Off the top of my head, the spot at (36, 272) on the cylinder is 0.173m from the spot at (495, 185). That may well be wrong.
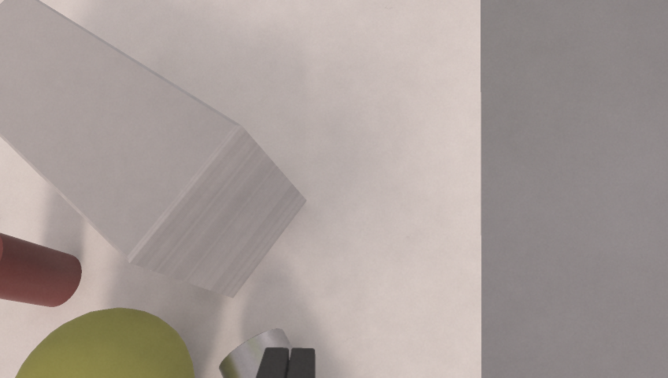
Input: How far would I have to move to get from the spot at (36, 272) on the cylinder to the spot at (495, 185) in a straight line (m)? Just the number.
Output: 0.195
